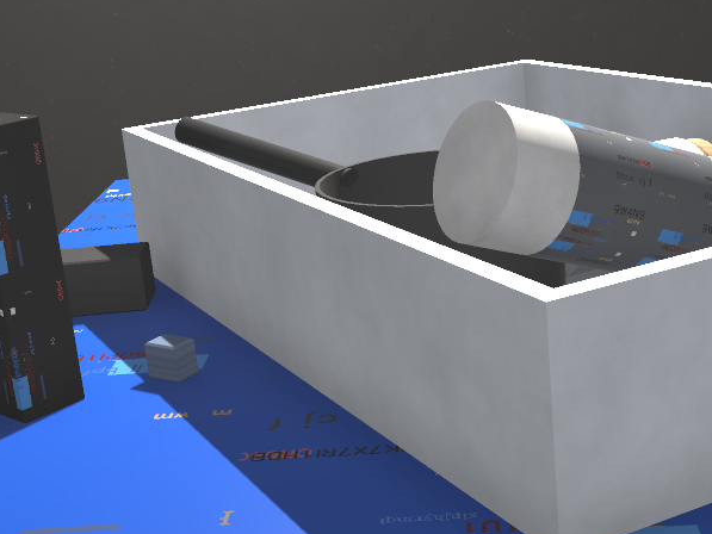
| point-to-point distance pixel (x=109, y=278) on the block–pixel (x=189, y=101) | 240.7 cm. |
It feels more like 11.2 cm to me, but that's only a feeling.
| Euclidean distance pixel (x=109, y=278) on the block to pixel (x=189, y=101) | 240.7 cm. |
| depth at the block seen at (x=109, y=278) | 96.4 cm. |
